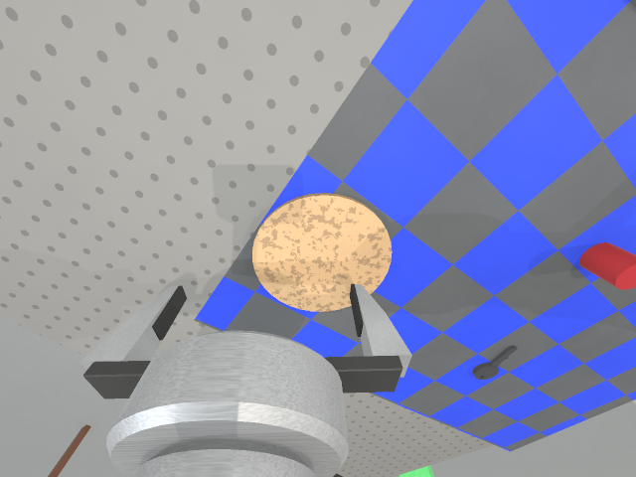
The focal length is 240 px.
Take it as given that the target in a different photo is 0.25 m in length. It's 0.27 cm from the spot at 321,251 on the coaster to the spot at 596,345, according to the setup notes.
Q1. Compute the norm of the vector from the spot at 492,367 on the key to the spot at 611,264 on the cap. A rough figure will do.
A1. 0.13 m

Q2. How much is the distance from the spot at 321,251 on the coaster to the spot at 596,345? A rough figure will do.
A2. That 0.27 cm doesn't fit this picture. I'd estimate 0.27 m.

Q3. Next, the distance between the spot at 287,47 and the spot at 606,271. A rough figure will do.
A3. 0.23 m

